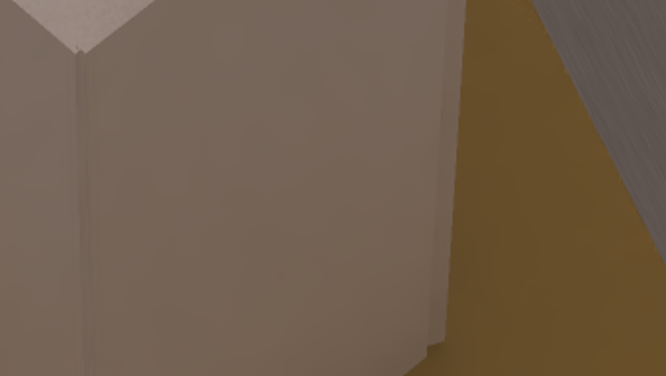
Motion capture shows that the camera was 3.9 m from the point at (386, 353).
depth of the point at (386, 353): 3.9 m
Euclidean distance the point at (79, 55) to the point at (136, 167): 0.15 m
